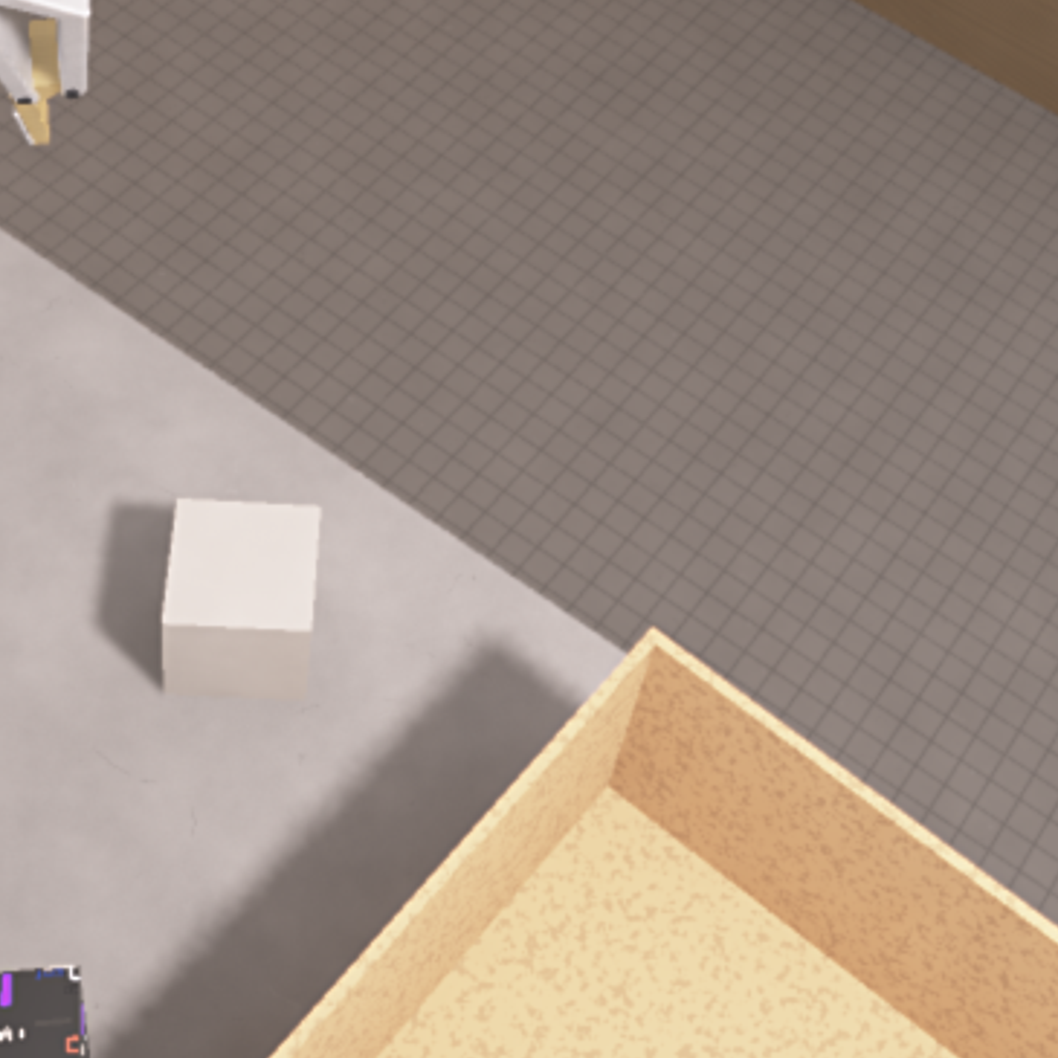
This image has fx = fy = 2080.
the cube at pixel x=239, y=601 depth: 811mm.
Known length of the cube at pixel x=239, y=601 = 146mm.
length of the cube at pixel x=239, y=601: 146mm.
